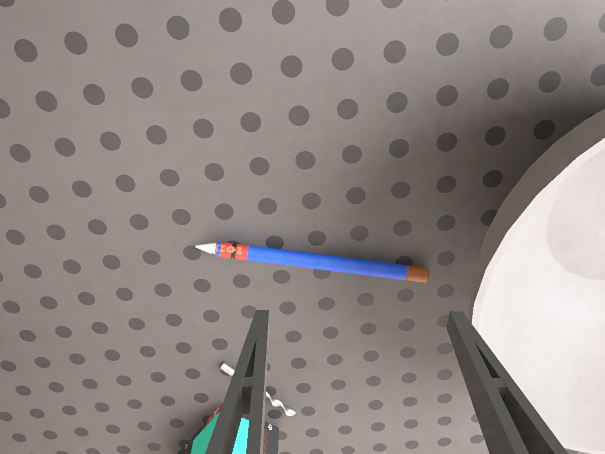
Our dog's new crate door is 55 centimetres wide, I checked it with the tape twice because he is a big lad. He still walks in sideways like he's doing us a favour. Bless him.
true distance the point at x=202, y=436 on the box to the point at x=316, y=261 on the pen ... 15.2 centimetres.
